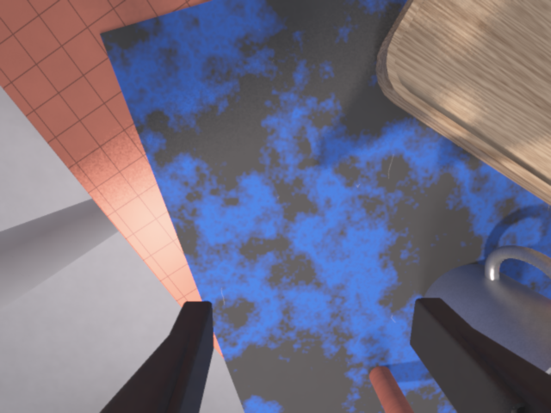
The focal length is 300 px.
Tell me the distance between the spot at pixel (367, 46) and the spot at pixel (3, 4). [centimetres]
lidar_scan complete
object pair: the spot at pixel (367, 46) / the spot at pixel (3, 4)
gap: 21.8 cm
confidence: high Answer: 21.8
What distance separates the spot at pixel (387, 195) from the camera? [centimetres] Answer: 21.2
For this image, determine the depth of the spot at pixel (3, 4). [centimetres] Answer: 17.4
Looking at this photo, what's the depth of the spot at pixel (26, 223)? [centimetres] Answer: 36.9
